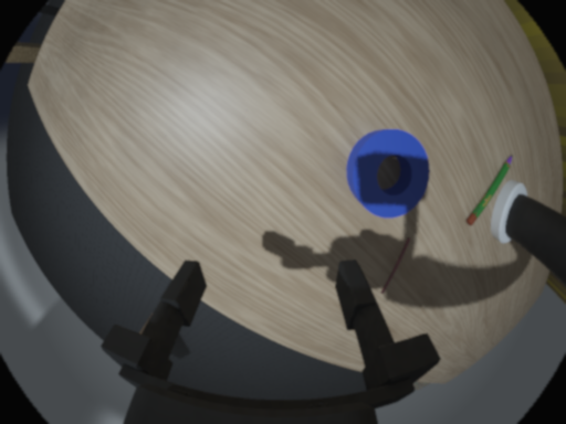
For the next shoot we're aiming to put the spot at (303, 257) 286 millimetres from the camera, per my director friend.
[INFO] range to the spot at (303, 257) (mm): 181
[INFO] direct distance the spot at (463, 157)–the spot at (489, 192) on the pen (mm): 65
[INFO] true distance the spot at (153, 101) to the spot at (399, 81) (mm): 217
